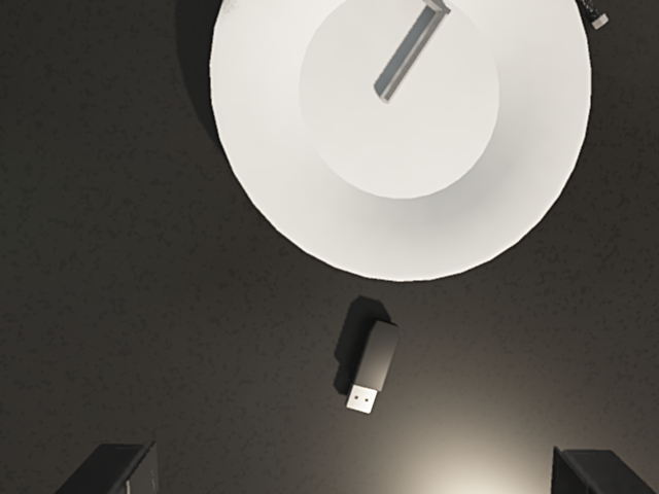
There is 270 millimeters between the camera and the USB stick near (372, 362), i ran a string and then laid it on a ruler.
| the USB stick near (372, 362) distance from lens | 270 millimeters |
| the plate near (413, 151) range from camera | 271 millimeters |
